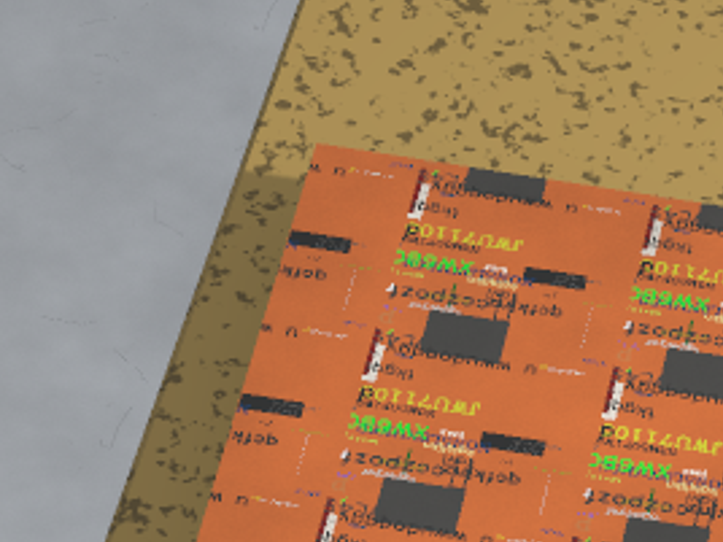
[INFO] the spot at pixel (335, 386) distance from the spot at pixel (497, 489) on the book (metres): 0.05
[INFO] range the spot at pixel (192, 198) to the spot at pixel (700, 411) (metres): 1.05
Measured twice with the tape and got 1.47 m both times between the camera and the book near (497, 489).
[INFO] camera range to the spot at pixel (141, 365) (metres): 2.45
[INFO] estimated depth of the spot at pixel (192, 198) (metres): 2.52
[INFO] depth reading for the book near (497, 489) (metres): 1.47
